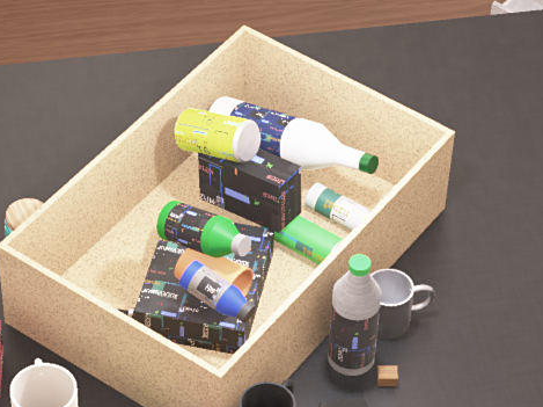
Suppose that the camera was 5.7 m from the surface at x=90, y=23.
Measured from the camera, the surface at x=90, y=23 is 5.7 m away.
